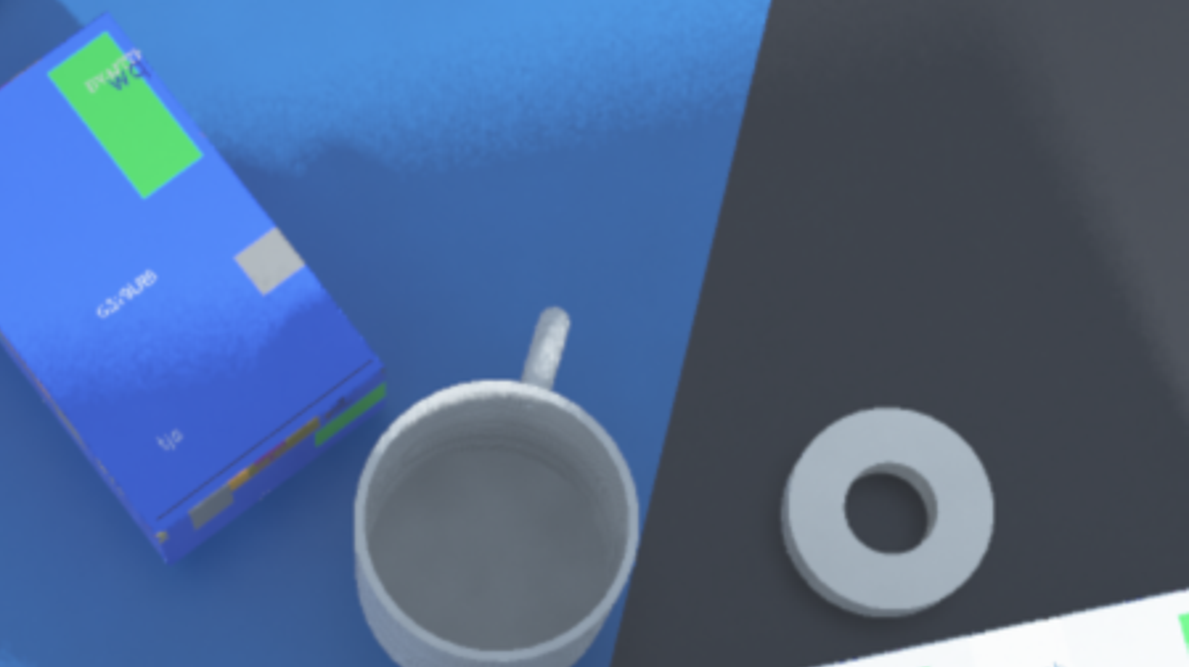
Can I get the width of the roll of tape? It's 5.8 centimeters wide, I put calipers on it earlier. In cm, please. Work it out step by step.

Real span ≈ 5.8 cm (from the question)
Answer: 5.8 cm
